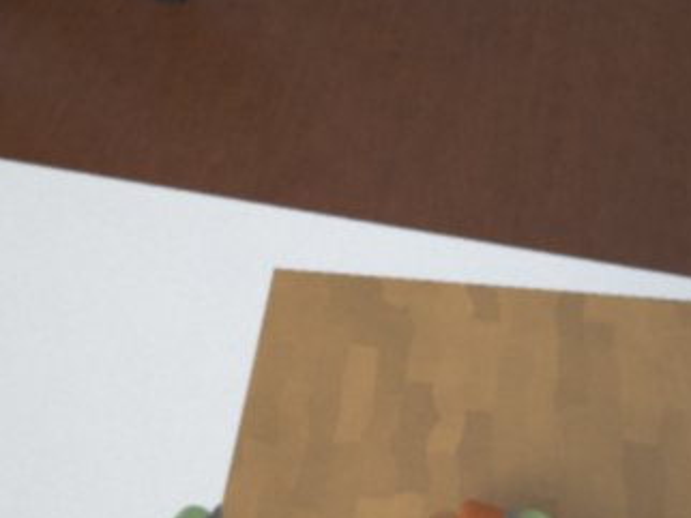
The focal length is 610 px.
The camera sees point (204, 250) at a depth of 32.8 cm.
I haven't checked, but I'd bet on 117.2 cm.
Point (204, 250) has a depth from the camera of 32.8 cm.
